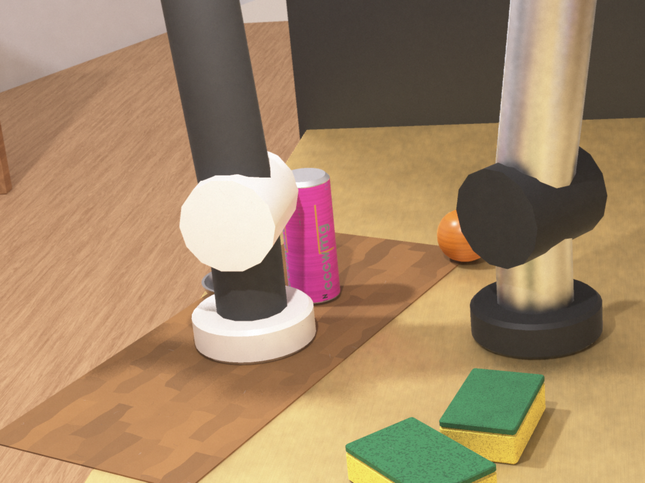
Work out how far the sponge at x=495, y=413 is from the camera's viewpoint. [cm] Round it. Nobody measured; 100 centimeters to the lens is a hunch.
112
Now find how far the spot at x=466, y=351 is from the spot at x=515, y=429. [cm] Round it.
22
